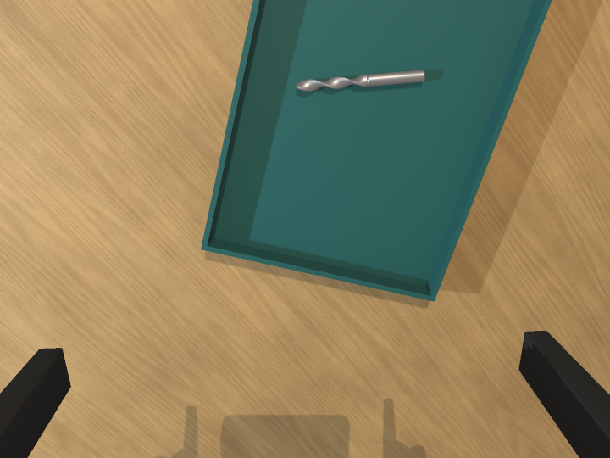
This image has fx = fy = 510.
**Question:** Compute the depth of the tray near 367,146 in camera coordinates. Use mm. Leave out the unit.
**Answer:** 280

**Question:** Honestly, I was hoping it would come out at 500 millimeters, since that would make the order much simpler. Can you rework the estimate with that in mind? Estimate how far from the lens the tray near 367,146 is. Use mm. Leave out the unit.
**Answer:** 280

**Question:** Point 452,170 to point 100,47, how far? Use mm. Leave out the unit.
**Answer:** 200

